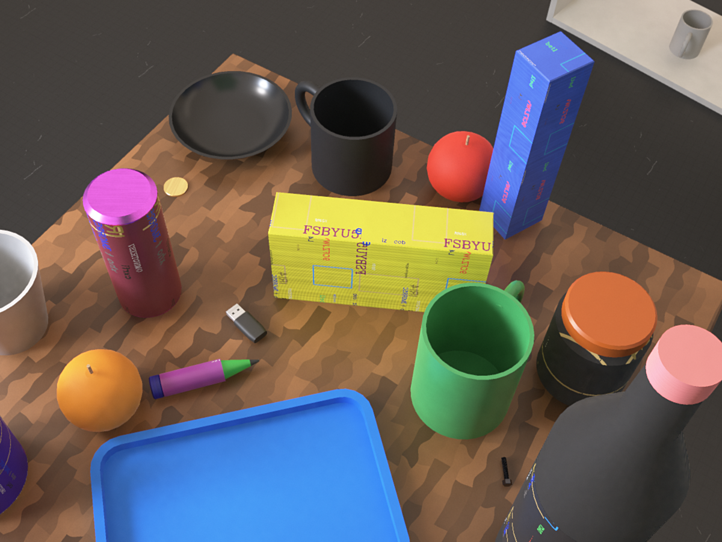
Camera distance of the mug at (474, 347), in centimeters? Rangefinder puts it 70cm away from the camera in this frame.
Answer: 70cm
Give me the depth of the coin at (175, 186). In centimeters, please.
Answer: 80cm
